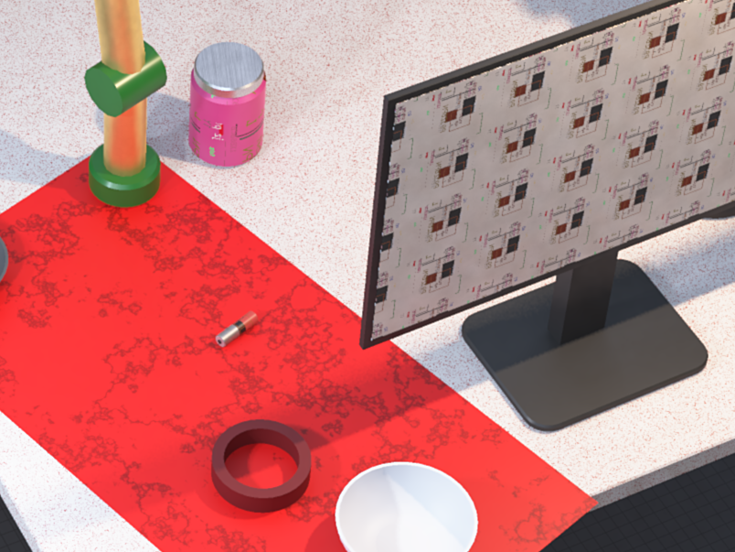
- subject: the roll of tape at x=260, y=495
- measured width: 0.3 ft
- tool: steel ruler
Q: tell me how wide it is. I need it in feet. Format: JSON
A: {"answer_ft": 0.3}
